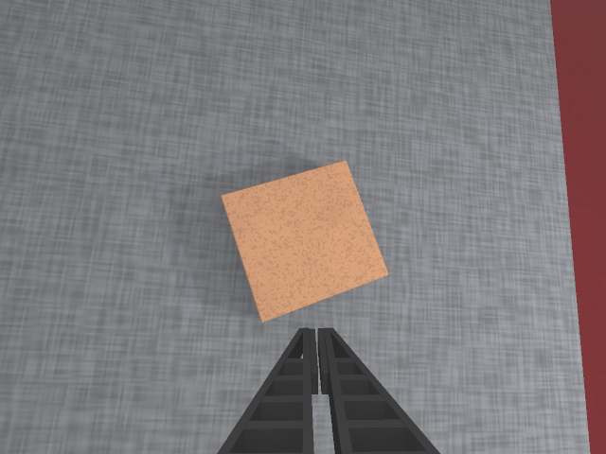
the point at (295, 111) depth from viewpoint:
13.2 in
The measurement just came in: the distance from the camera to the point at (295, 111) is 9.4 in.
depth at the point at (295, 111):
9.4 in
